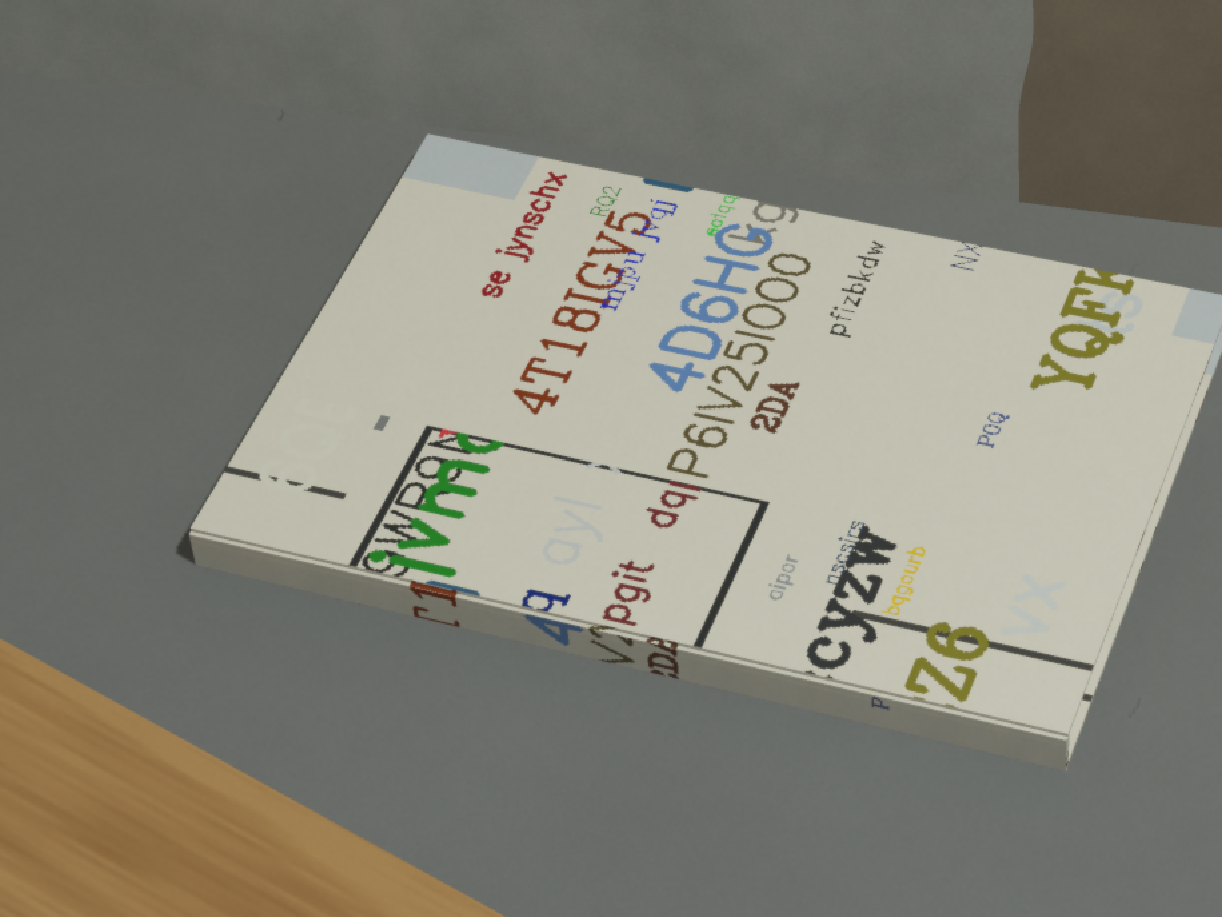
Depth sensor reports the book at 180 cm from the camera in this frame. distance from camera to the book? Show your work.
Depth = 180.0 cm (given)
So the depth is 180.0 cm.
